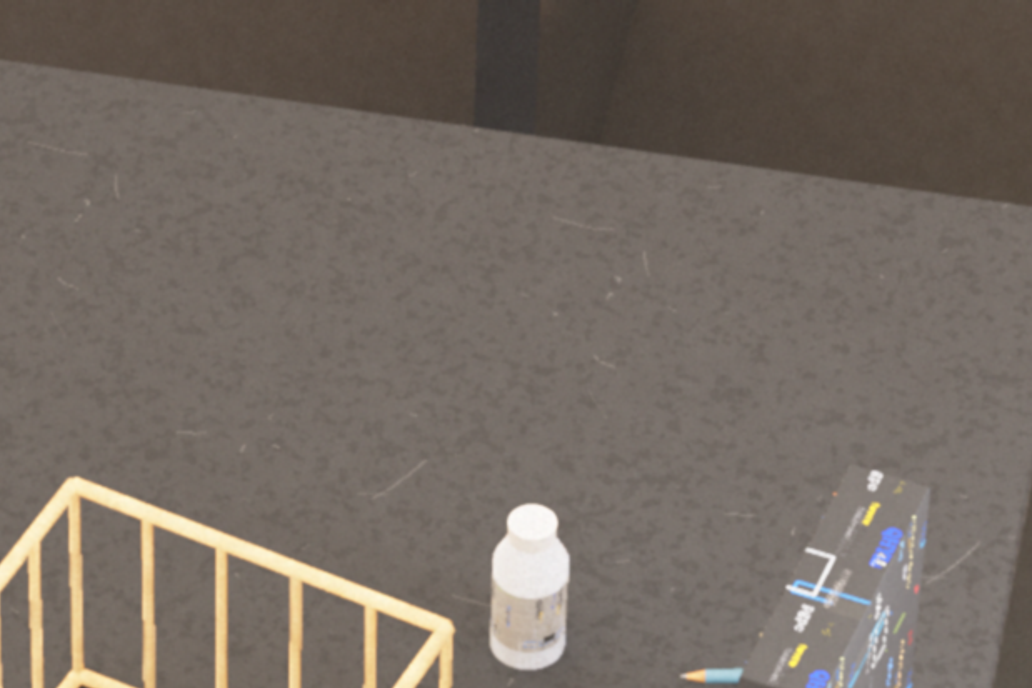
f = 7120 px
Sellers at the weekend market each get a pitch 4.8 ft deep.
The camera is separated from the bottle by 14.7 ft.
